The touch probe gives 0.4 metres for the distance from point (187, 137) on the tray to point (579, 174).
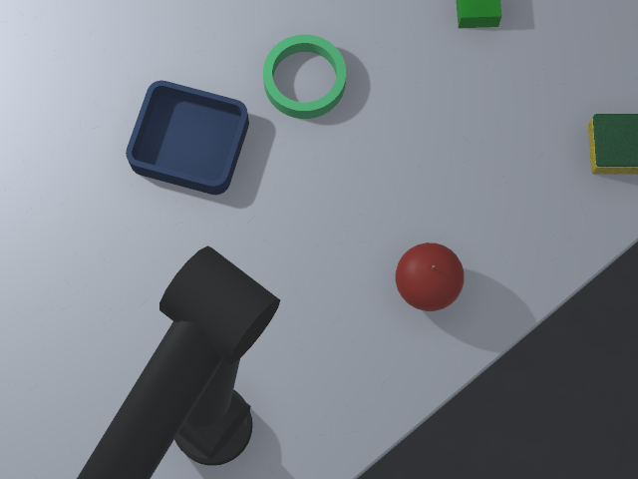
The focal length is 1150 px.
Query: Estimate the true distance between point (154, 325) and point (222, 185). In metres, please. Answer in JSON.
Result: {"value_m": 0.15}
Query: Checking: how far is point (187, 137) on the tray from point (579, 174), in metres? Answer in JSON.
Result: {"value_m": 0.4}
